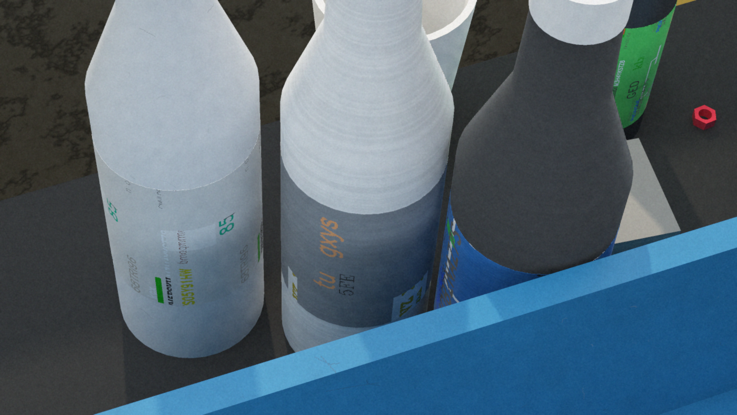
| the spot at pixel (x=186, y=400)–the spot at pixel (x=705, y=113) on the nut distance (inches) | 13 |
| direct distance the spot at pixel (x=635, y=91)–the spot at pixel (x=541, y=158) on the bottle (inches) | 7.7 |
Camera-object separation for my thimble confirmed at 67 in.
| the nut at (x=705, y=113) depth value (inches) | 28.1 |
